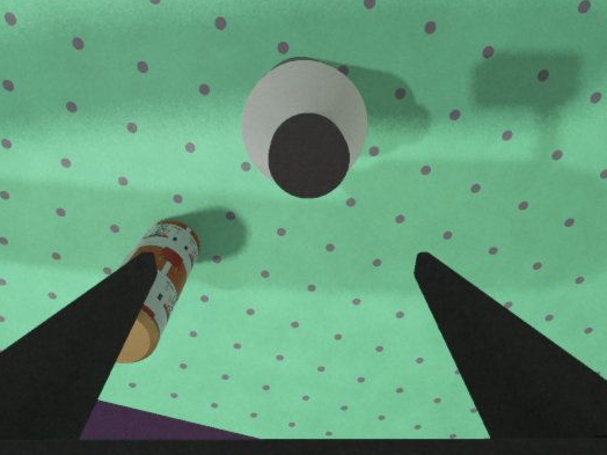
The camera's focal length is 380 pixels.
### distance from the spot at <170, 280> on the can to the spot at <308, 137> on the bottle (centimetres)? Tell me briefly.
approx 19.6 centimetres

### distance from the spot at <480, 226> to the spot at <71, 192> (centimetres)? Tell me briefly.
roughly 38.5 centimetres

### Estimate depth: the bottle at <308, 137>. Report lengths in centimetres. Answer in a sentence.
I'd estimate 13.4 centimetres.

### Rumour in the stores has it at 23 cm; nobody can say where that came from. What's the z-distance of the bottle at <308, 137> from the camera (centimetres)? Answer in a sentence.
That's 13.4 centimetres.

